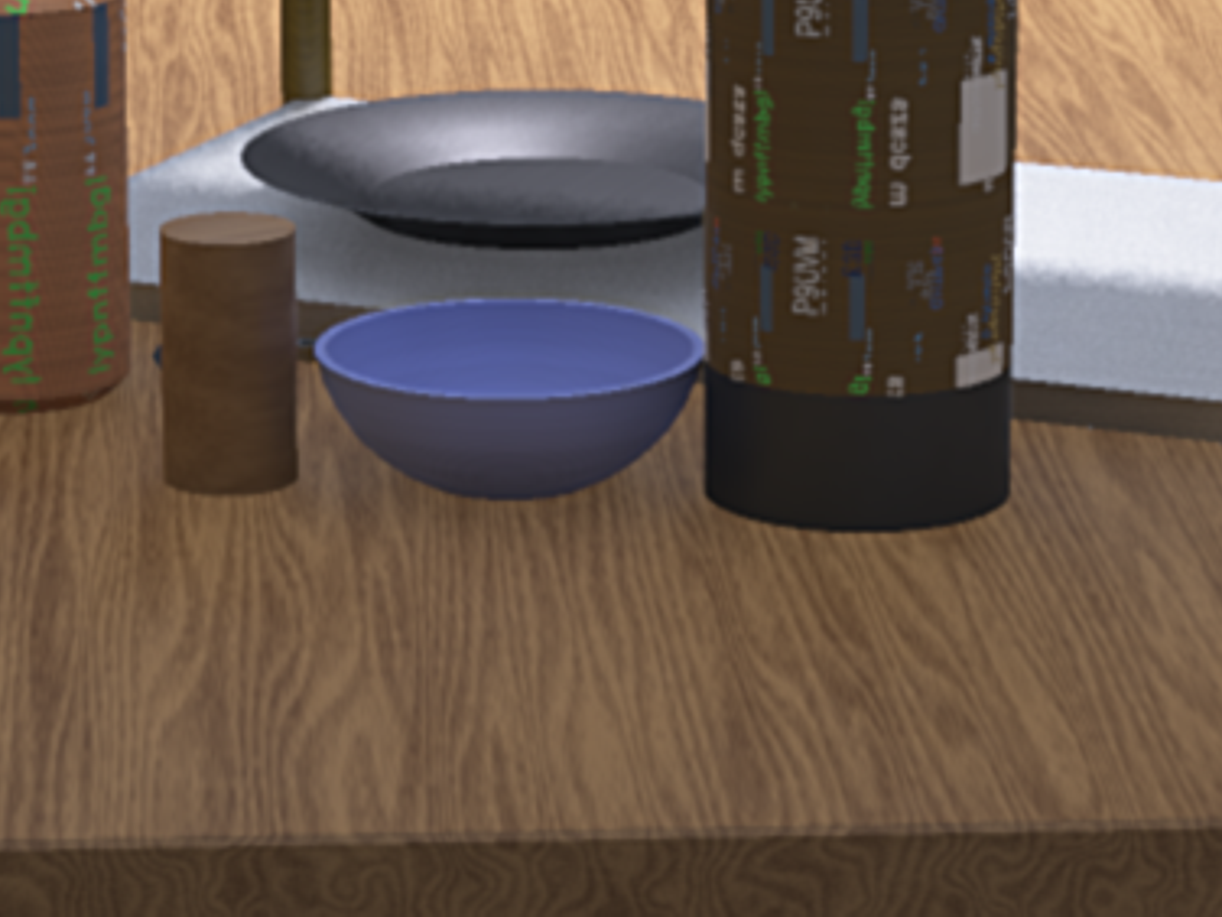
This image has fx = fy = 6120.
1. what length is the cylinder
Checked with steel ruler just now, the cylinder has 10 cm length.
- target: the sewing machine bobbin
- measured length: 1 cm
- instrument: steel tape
10 cm.
